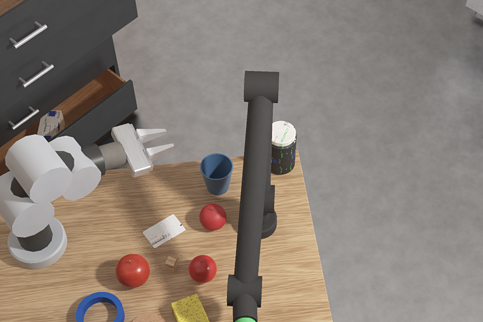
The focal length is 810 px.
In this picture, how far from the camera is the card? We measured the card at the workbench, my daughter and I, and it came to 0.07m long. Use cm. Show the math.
Real span = 7.0 cm (as stated)
Edge pixels: (148, 240), (179, 221)
Apparent span = √((179 - 148)² + (240 - 221)²) = 36 px
Depth = focal length × real span / apparent span = 810 × 7.0 / 36 = 157.5 cm
